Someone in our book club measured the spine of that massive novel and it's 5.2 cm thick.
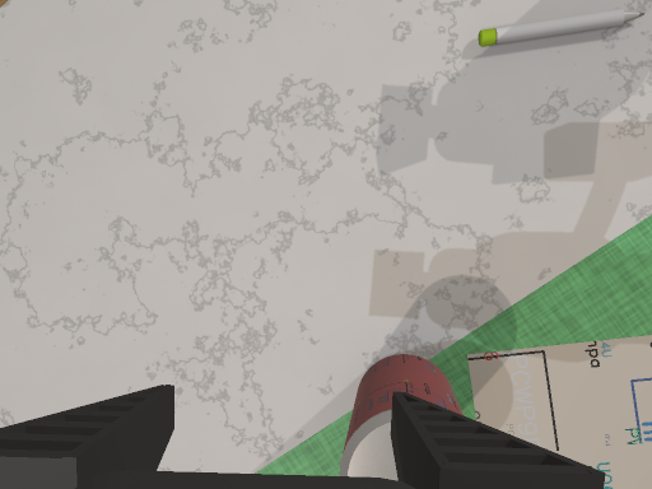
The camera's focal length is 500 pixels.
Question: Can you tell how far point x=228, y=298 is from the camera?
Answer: Approximately 36.3 cm.

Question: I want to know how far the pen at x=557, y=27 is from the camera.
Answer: Approximately 32.4 cm.

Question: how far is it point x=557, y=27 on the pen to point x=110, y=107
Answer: Approximately 31.6 cm.

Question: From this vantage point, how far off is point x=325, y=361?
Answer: Approximately 35.4 cm.

